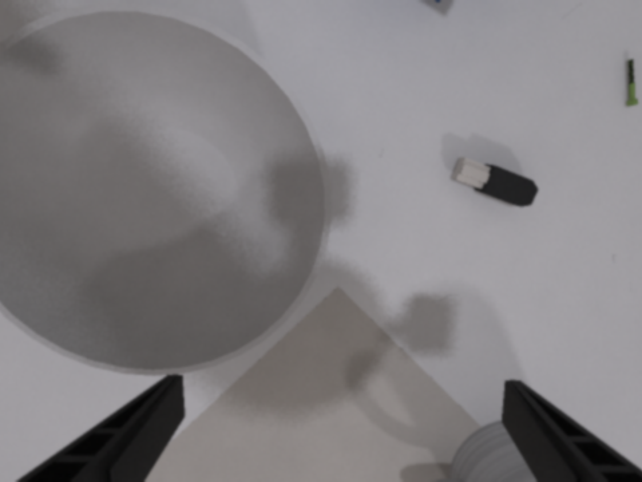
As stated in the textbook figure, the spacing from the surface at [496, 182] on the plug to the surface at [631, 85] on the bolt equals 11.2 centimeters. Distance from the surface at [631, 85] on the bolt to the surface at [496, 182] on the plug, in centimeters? It comes to 11.2 centimeters.
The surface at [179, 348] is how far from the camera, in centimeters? 25.4 centimeters.
